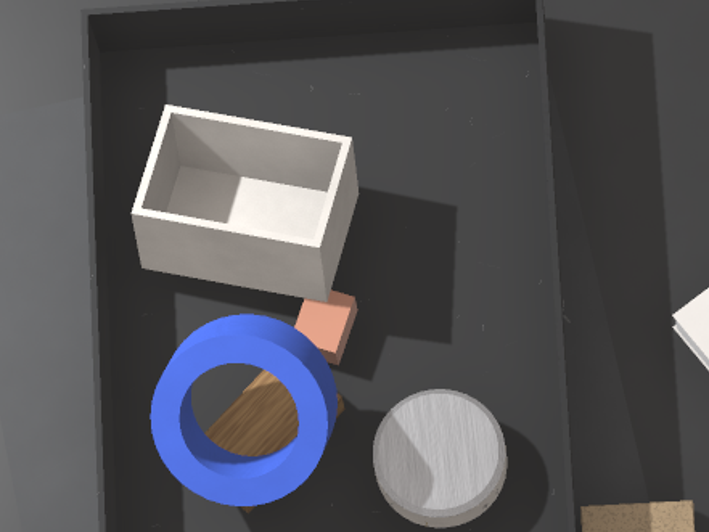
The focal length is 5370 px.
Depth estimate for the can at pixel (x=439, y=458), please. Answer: Relative to the camera, the can at pixel (x=439, y=458) sits at a depth of 3.42 m.
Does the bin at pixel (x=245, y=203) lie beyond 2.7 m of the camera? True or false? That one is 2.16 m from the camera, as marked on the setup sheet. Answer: false
